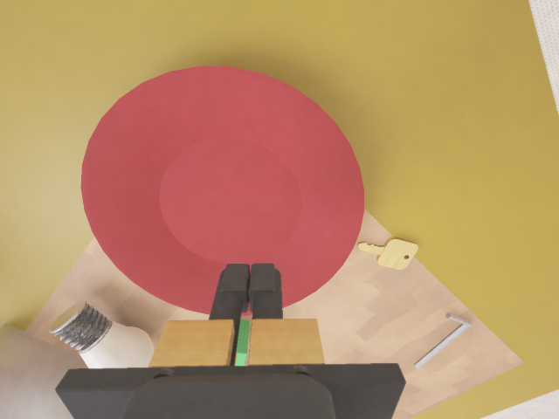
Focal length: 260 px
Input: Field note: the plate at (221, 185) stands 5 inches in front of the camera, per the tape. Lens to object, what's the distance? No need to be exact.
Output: 5 inches
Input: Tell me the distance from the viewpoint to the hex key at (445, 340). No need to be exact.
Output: Approximately 8 inches
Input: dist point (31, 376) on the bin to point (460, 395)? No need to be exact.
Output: Approximately 13 inches
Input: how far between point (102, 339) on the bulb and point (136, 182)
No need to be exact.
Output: Approximately 4 inches
